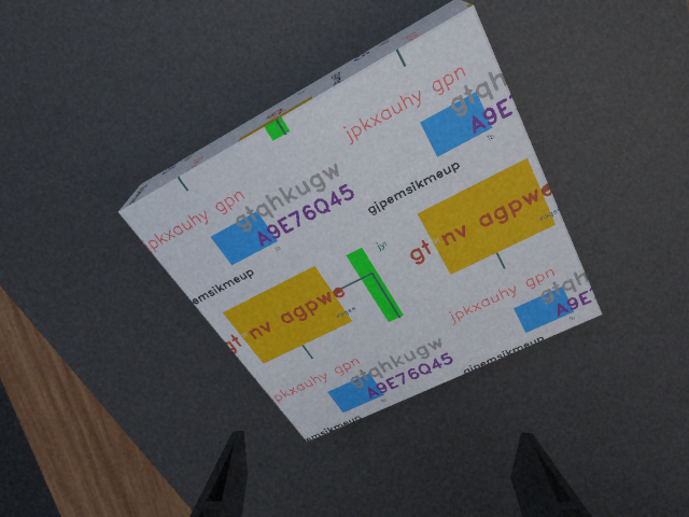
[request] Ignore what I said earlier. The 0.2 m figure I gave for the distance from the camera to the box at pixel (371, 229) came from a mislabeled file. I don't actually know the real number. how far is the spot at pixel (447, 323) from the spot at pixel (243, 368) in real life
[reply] 0.106 m
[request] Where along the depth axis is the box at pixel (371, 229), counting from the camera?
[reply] 0.211 m
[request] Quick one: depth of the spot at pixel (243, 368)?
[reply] 0.278 m
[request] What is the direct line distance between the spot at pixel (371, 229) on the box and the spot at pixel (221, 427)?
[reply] 0.149 m
